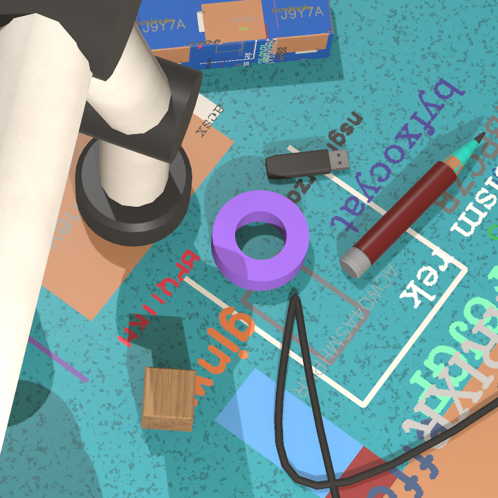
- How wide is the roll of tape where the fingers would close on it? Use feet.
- around 0.2 feet
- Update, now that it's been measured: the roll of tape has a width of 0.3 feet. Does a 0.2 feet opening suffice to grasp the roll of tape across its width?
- no
